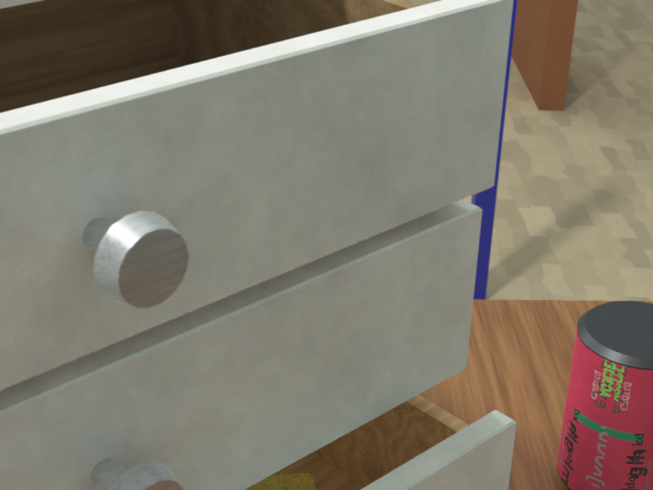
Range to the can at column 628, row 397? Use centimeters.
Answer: 70.9 cm.
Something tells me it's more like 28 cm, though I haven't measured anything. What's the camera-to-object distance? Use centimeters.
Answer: 70.9 cm.
